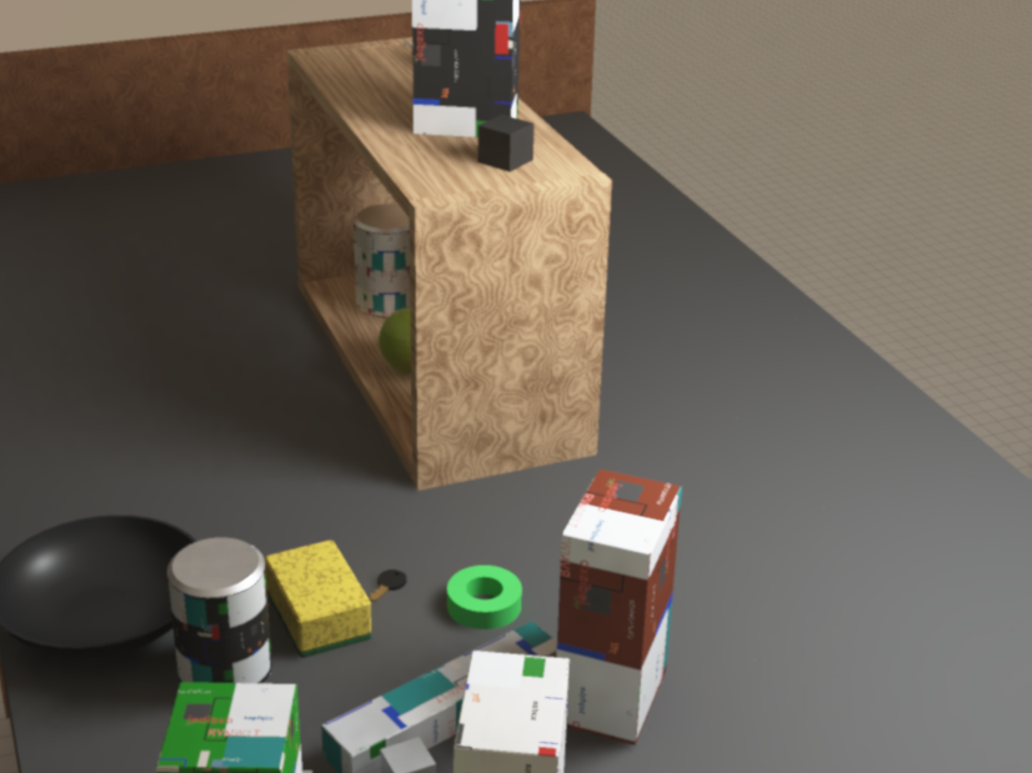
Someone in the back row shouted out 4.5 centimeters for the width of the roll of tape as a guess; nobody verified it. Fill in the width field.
About 6.1 centimeters
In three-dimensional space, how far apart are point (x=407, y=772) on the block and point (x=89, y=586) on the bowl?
About 37.6 centimeters
